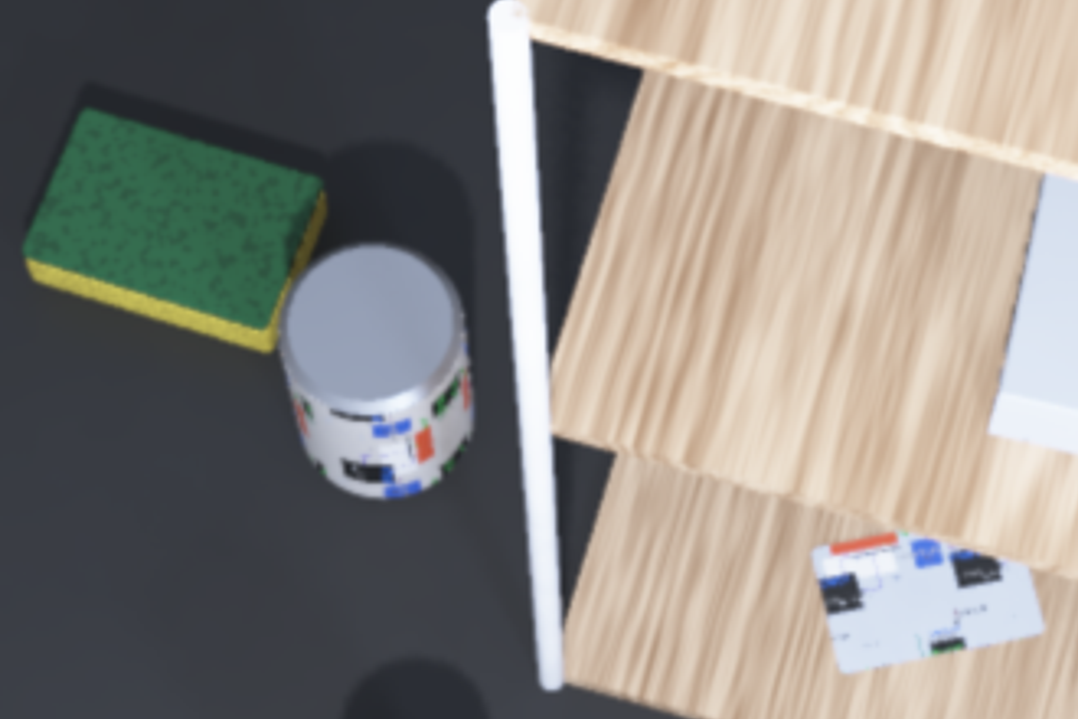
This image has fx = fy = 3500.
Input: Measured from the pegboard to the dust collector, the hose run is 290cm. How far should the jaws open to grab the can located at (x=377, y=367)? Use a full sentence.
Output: The can located at (x=377, y=367) has a width of 7cm.
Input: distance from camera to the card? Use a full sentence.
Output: The distance from the camera to the card is 144cm.
